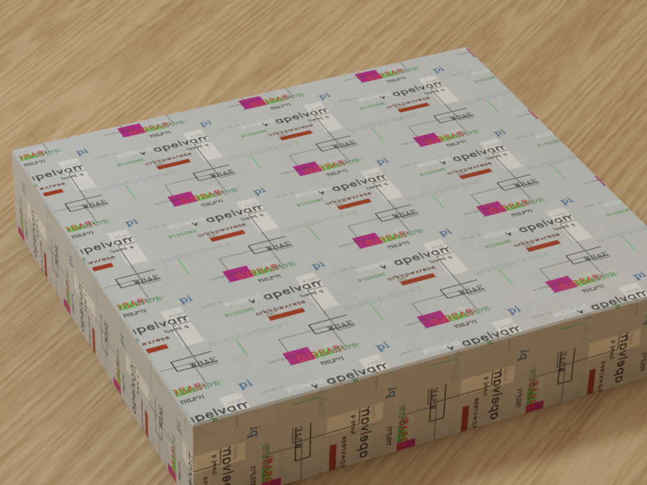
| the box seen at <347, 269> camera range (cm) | 91.2 |
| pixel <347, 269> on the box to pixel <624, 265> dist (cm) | 11.1 |
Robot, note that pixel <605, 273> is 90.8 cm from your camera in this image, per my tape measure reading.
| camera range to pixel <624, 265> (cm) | 91.3 |
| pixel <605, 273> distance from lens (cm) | 90.8 |
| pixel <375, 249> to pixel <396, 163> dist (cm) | 6.3 |
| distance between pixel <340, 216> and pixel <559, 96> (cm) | 20 |
